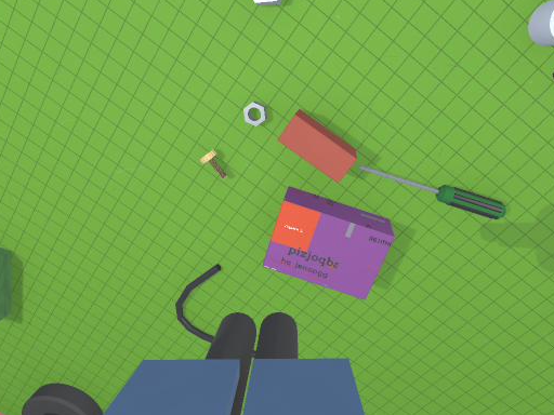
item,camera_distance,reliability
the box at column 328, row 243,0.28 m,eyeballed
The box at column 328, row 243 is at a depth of 0.275 m.
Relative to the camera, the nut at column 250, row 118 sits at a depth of 0.277 m.
